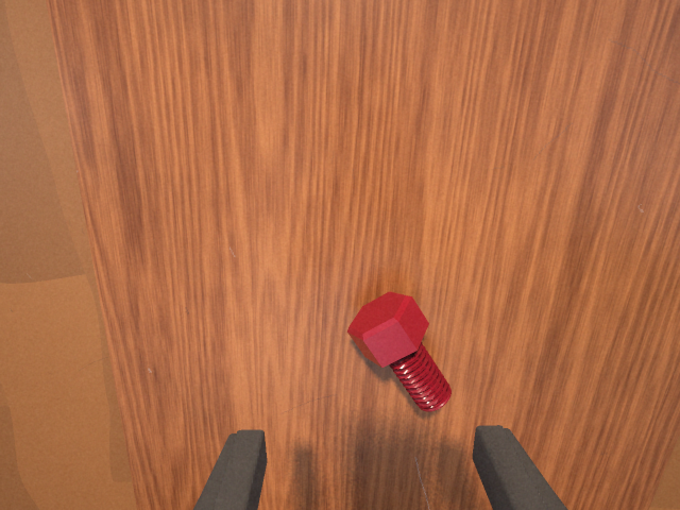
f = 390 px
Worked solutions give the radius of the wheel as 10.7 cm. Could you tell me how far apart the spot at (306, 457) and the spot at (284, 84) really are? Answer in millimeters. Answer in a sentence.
The straight-line distance between the spot at (306, 457) and the spot at (284, 84) is 167 mm.
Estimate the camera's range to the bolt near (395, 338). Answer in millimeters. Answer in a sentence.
In camera coordinates, the bolt near (395, 338) has a depth of 136 mm.
